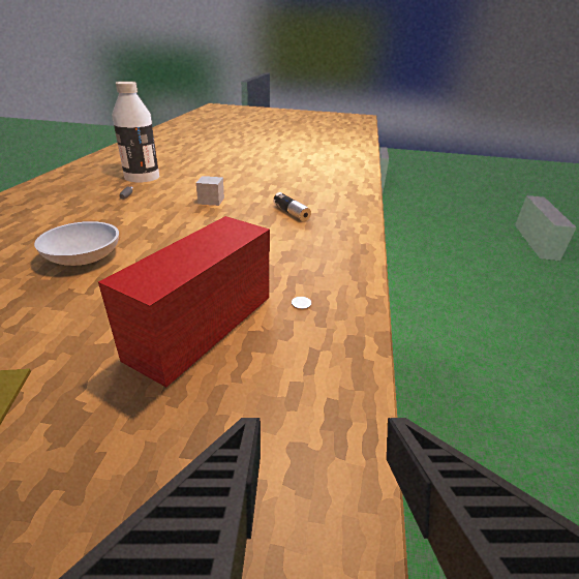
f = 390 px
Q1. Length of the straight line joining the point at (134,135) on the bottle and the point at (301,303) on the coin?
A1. around 44.1 cm

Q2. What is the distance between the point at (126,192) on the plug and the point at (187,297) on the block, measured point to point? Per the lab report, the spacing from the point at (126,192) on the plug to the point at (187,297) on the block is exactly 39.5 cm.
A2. 39.5 cm

